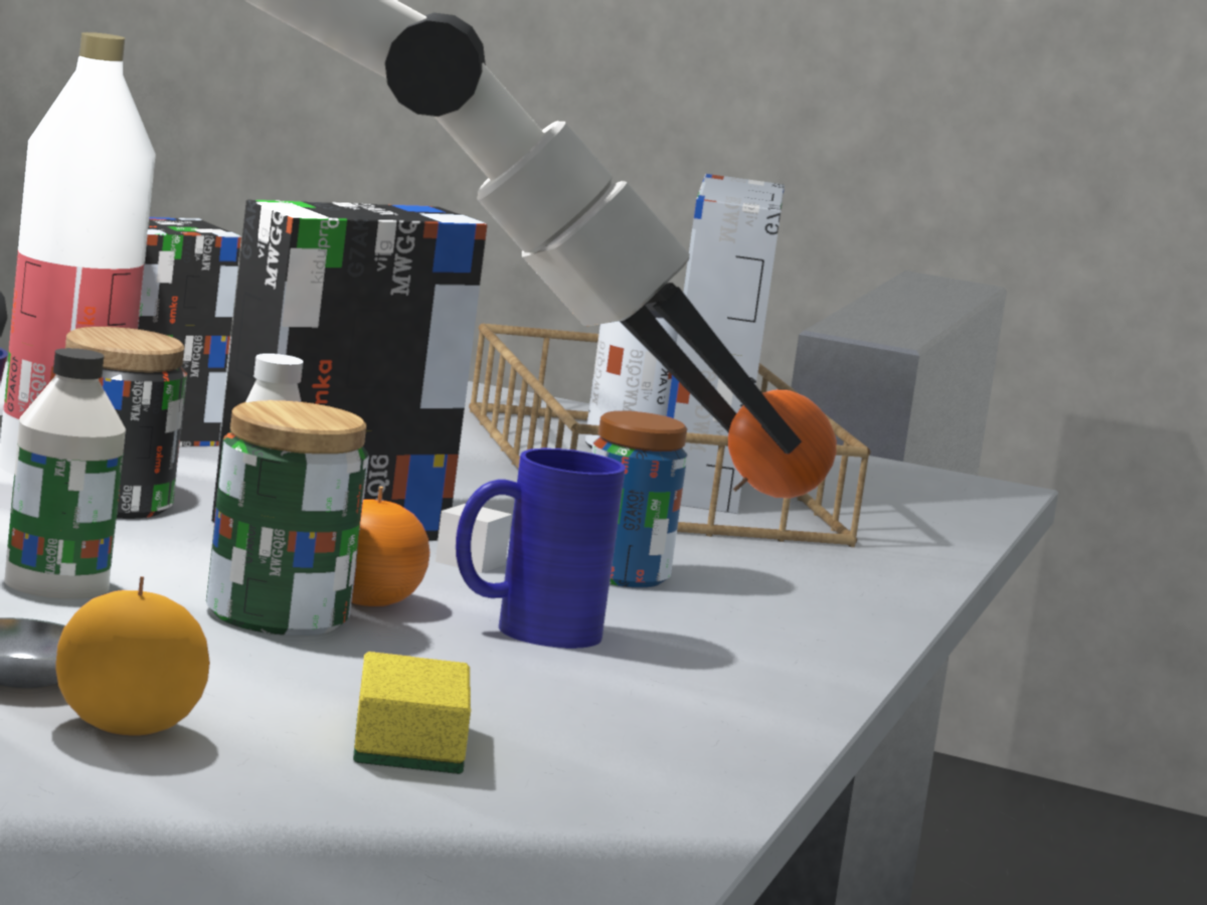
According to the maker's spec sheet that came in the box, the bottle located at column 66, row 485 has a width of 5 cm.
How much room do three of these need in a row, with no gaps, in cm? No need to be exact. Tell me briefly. It works out to 15 cm.
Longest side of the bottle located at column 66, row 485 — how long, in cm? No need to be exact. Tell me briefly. 12 cm end to end.
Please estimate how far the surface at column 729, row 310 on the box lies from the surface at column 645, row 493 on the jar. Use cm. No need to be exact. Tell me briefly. I get 23 cm.
